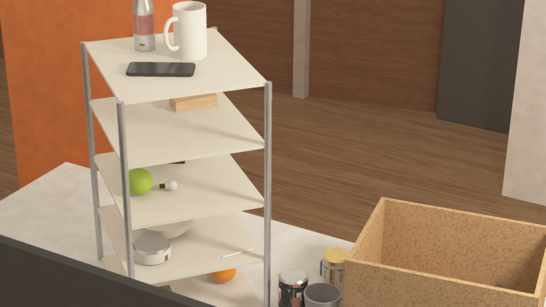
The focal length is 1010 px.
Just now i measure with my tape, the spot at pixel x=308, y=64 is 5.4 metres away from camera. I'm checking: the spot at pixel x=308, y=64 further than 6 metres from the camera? No
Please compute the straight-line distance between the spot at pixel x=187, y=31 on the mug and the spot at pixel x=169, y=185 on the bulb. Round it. 0.3 metres
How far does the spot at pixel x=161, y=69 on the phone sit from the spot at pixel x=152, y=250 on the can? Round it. 0.4 metres
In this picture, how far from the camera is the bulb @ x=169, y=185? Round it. 2.2 metres
